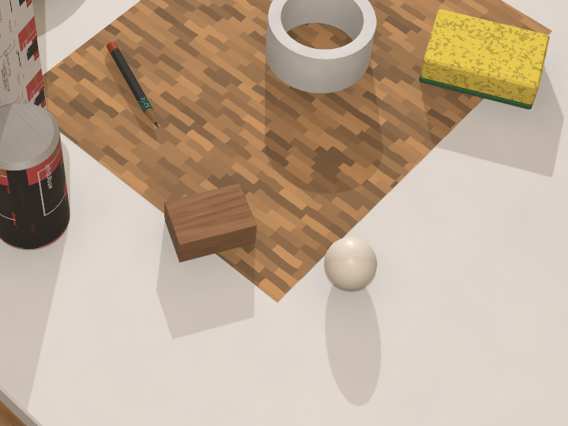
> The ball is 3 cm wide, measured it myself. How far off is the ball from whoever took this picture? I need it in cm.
The camera is 72.4 centimetres from the ball.
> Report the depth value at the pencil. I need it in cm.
The depth is 83.3 centimetres.
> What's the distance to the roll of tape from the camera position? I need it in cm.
The depth is 86.3 centimetres.
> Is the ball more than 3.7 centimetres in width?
No
